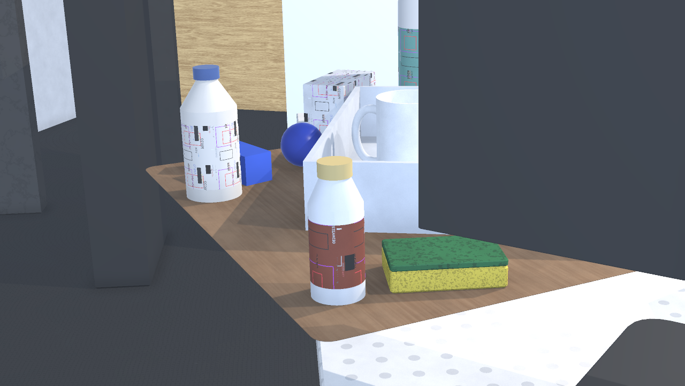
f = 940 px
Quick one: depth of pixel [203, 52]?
446.3 cm

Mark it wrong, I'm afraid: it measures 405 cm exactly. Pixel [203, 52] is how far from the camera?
405 cm

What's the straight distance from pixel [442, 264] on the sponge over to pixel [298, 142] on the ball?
37.7 cm

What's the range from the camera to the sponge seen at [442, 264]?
74.1 cm

